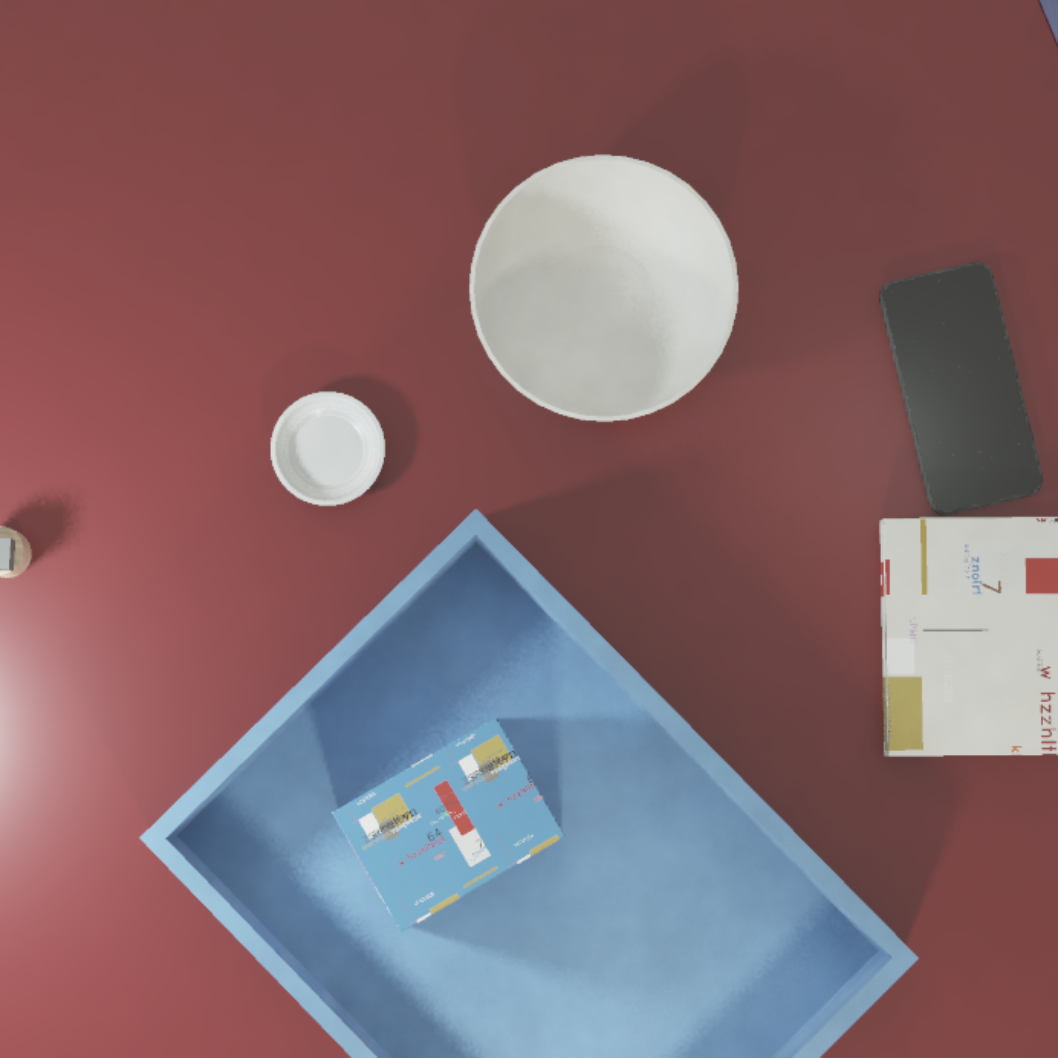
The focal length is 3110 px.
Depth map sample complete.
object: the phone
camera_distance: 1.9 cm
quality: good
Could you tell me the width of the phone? Roughly 8 cm
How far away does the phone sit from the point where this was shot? 1.9 cm can't be right. It looks like about 206 cm.
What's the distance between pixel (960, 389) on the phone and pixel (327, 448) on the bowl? Roughly 42 cm
